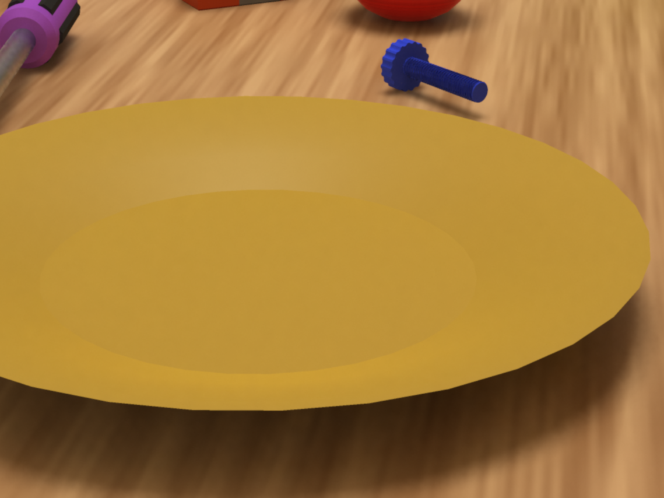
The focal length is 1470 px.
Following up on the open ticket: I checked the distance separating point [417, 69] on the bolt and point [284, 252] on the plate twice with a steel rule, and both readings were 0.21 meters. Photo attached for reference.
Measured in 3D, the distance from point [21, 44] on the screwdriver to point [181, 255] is 0.238 meters.
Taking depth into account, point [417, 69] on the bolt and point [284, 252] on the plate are 0.21 meters apart.
